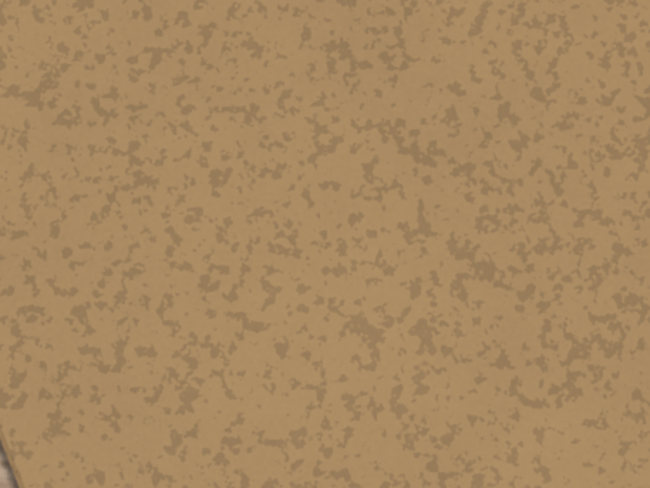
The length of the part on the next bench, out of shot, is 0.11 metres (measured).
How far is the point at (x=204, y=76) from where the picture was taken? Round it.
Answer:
Roughly 0.41 metres
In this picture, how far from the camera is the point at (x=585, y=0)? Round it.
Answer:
Roughly 0.42 metres
